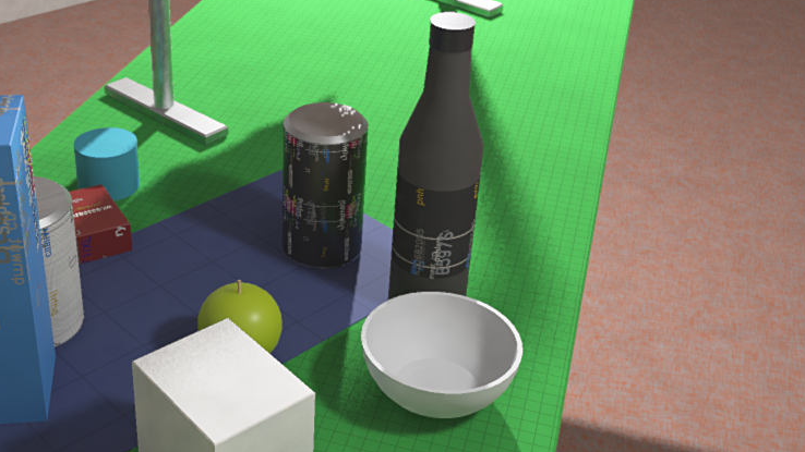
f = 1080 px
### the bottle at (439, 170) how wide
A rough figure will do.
For the bottle at (439, 170), the width is 6 cm.

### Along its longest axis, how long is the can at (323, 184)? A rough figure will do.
Along its longest axis, the can at (323, 184) measures 13 cm.

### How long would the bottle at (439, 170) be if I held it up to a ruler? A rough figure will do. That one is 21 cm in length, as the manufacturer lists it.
The longest visible dimension of the bottle at (439, 170) is 21 cm.

